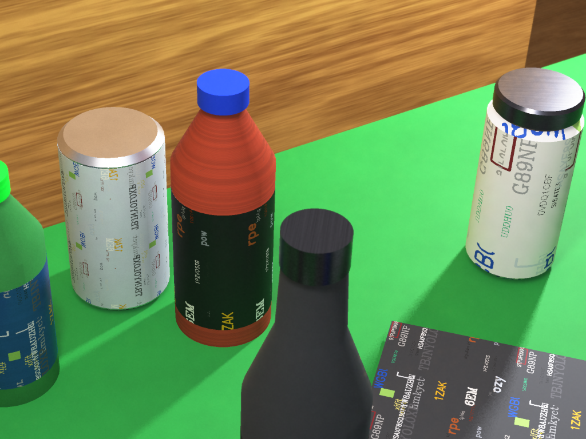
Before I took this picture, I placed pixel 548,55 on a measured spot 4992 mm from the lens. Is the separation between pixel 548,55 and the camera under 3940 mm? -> No
